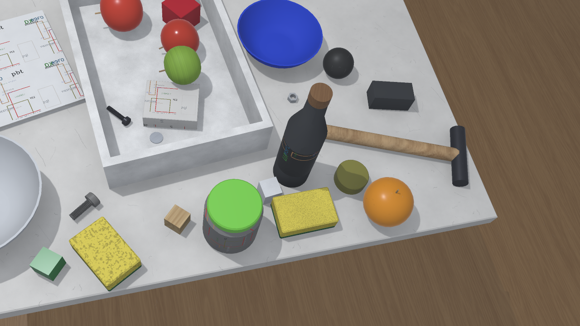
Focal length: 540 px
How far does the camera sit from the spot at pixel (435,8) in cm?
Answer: 245
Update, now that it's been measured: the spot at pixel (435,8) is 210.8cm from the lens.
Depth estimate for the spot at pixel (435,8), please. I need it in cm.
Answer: 210.8
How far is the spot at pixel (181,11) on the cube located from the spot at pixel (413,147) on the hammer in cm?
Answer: 40.5
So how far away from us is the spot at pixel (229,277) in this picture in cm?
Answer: 148.5
